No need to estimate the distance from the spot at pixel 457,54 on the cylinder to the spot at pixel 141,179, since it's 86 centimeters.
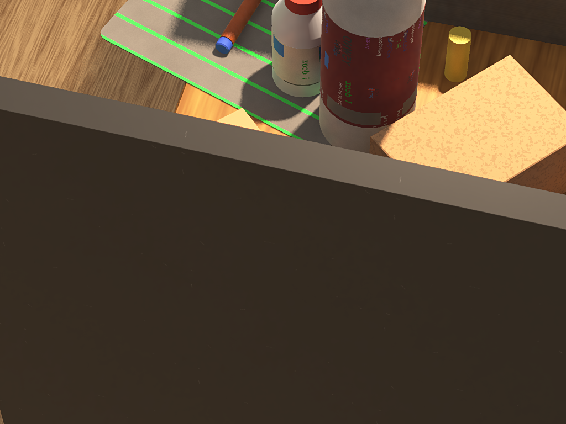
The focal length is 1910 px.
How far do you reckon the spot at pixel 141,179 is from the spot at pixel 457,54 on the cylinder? 86 centimeters
